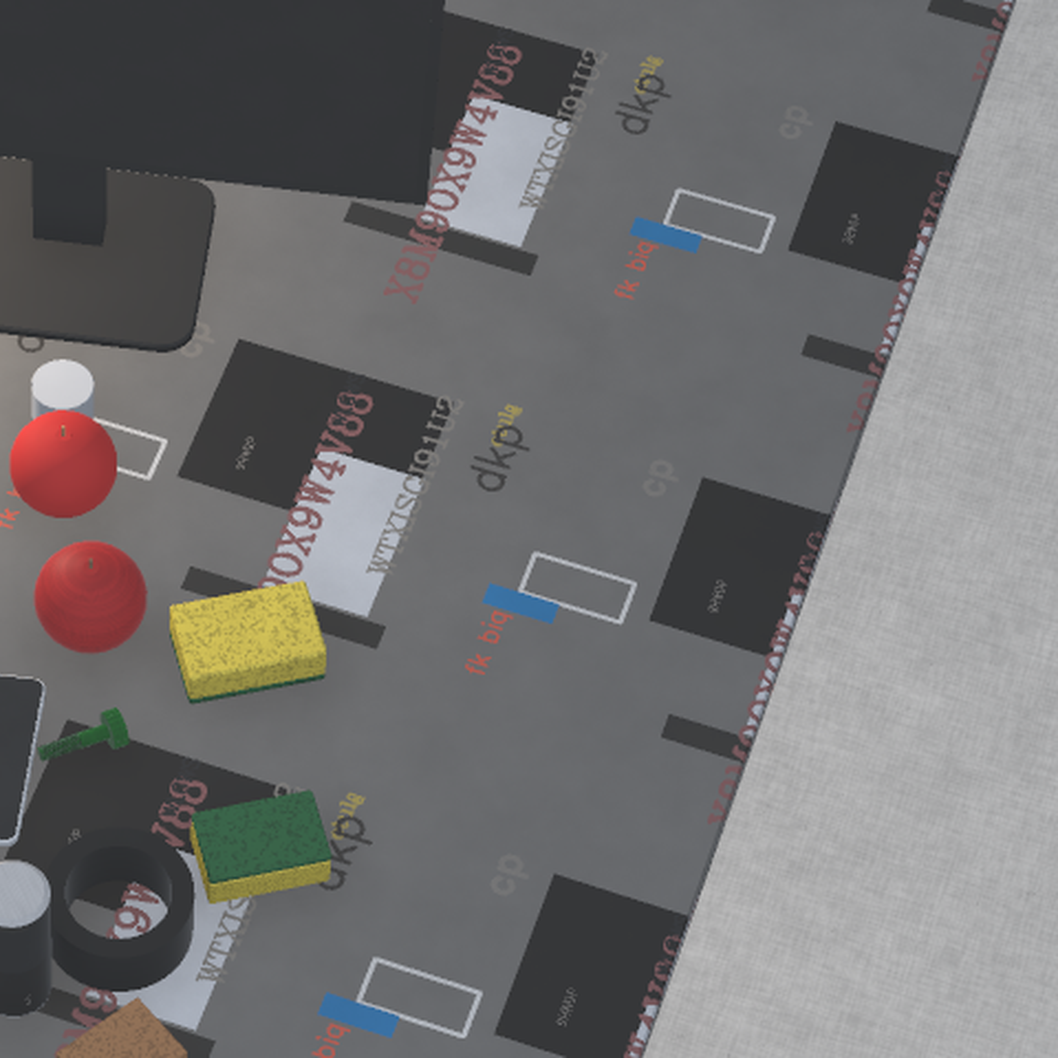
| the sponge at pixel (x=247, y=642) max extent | 0.11 m |
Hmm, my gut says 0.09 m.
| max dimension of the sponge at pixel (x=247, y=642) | 0.11 m |
